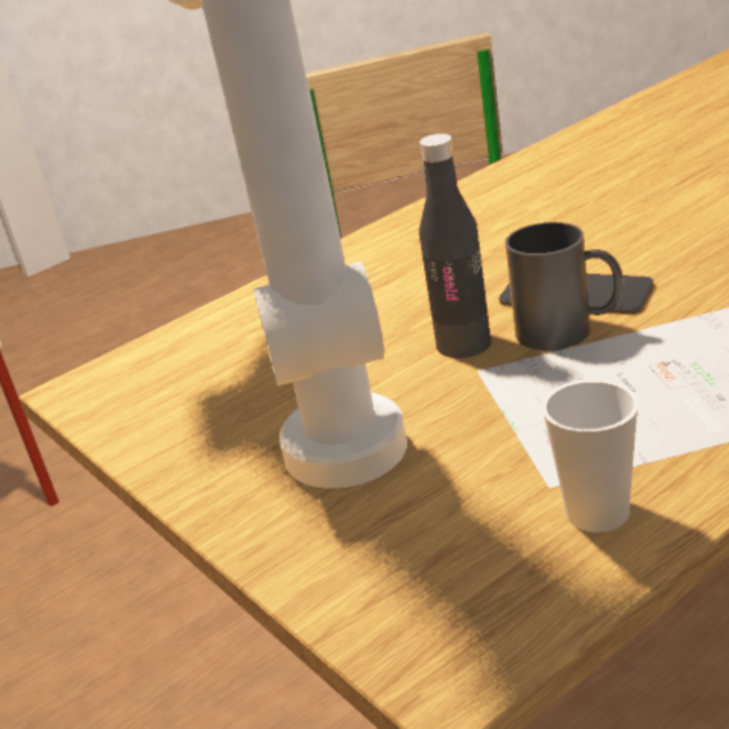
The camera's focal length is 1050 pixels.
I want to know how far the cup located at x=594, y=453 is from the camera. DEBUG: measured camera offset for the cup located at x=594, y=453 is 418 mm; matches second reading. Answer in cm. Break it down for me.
Depth = 41.8 cm (from the question)
There's nothing to calculate: the depth is 41.8 cm.
